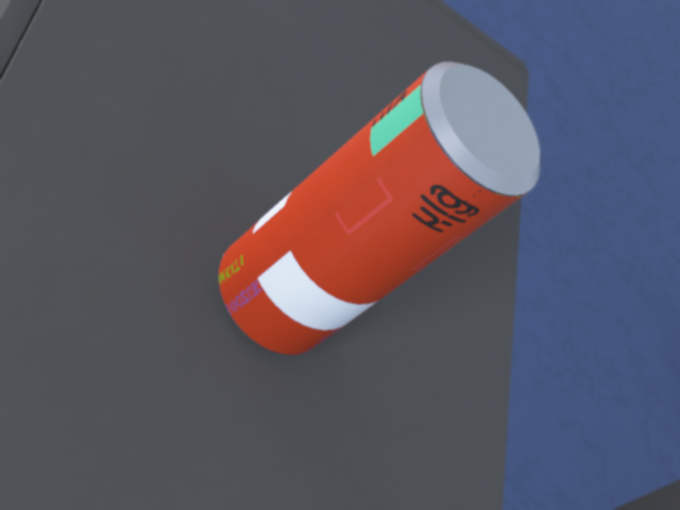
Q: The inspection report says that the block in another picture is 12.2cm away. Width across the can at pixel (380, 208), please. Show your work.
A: Distance from the camera ≈ 42.4 cm
Endpoints: (328, 158), (424, 266)
Span in pixels = sqrt((424 - 328)^2 + (266 - 158)^2) = 144 px
Focal length ≈ 1190 px
True span = distance from the camera * span in pixels / focal length = 42.4 * 144 / 1190 = 5.1 cm
